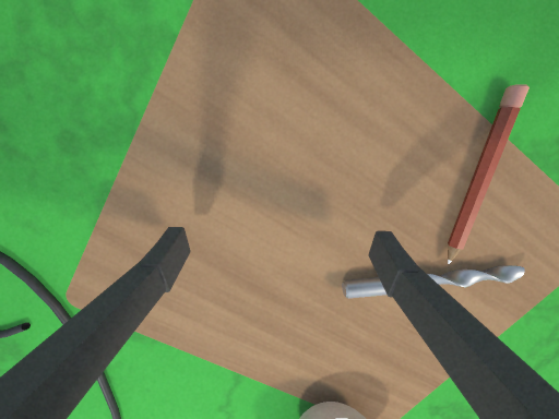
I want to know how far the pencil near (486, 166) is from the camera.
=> Roughly 0.123 meters.
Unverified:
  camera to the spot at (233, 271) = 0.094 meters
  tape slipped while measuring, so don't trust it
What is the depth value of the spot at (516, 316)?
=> Somewhere near 0.17 meters.
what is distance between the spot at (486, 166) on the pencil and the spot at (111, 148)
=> 0.211 meters or so.
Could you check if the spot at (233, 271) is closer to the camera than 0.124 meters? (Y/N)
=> N
